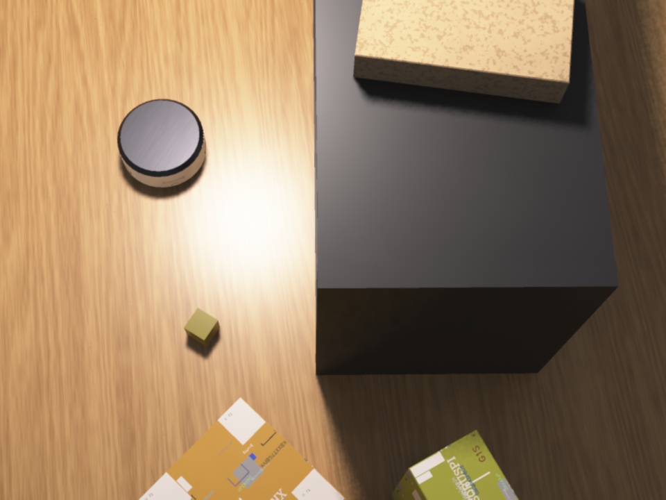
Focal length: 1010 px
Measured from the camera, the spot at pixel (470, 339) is 0.834 meters away.
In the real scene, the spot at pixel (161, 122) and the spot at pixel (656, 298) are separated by 0.514 meters, point to point.
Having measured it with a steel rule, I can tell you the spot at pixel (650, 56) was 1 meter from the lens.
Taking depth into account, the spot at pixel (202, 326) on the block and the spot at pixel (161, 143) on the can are 0.175 meters apart.
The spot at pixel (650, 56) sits 1 meter from the camera.
